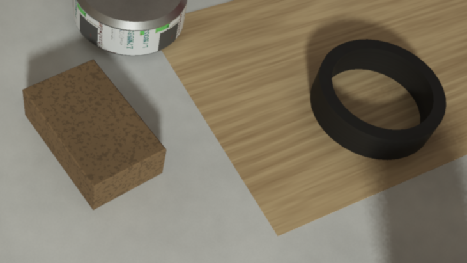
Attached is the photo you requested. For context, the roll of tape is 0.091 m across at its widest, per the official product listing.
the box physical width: 0.059 m
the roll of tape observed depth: 0.522 m
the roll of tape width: 0.091 m
